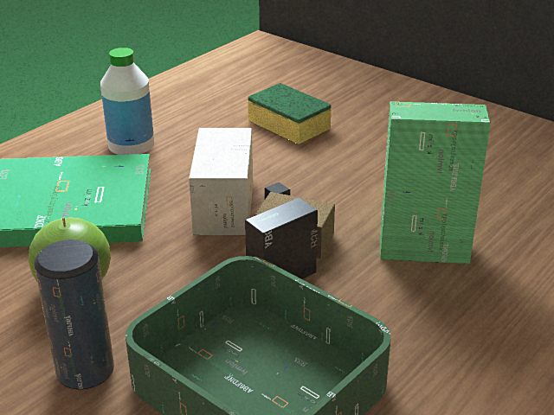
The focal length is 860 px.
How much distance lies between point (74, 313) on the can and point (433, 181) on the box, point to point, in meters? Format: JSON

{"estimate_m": 0.383}

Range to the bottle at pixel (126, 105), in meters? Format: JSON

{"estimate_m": 1.093}

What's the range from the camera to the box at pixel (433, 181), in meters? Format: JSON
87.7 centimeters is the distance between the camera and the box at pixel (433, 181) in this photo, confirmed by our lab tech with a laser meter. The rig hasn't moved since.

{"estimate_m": 0.877}

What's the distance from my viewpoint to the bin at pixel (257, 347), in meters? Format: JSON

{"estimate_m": 0.815}

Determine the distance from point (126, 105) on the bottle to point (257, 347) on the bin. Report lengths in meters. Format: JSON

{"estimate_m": 0.42}

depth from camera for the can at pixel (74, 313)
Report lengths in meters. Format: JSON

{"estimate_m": 0.722}

